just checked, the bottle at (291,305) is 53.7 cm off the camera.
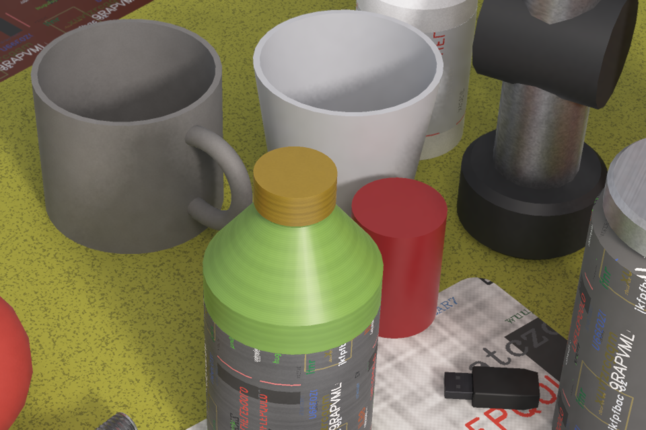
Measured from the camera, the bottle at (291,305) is 53.7 cm away.
